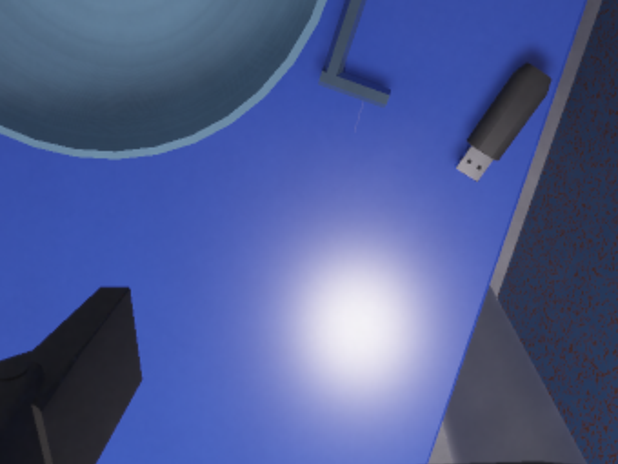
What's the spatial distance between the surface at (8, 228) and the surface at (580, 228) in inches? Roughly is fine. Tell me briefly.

approx 32 inches

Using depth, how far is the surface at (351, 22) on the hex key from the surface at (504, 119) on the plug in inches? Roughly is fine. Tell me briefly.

Approximately 3 inches.

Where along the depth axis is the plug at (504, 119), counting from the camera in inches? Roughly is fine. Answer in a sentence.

It's roughly 10 inches from the lens.

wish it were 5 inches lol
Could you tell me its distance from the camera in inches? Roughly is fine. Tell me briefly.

About 10 inches from the camera.

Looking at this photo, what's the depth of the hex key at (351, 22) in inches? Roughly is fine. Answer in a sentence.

That's 9 inches.

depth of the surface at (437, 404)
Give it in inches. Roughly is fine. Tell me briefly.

Somewhere near 12 inches.

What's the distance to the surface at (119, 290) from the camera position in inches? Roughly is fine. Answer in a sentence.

The camera is 4 inches from the surface at (119, 290).

